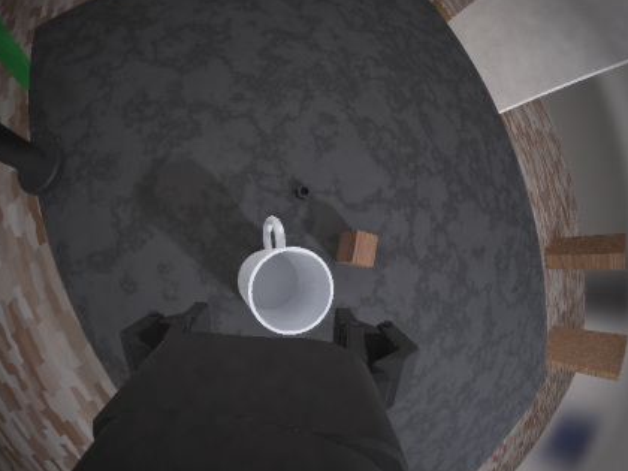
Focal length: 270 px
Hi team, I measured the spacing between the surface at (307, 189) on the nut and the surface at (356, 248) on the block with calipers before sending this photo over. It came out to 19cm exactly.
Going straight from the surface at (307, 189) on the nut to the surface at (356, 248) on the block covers 19cm.
